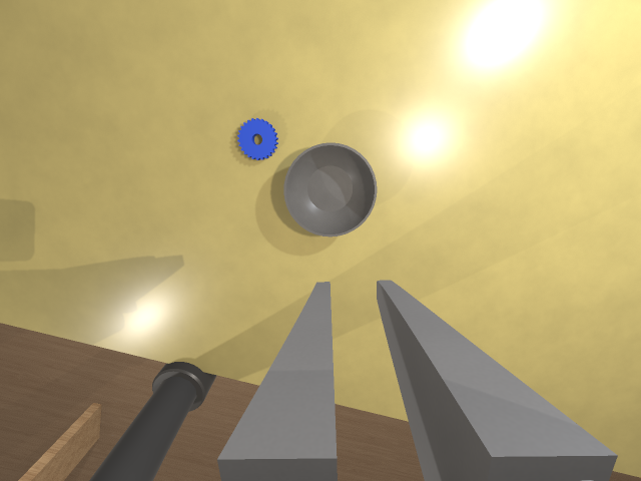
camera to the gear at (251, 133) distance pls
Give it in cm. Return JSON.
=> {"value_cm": 36.6}
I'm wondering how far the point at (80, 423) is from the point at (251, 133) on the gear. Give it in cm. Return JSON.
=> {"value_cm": 203.3}
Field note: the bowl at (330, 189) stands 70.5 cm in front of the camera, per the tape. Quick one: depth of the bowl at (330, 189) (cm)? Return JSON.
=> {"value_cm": 70.5}
